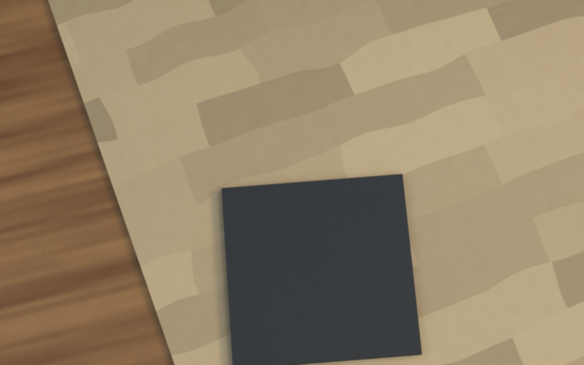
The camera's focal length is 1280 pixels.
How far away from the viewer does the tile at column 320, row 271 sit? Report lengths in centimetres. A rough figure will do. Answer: about 42 centimeters
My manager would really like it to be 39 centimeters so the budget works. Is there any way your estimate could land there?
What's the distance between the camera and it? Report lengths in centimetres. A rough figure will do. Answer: about 42 centimeters
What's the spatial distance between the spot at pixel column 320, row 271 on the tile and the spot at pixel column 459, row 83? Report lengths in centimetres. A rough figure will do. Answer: about 8 centimeters
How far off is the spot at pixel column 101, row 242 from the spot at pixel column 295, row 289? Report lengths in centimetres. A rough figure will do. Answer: about 7 centimeters
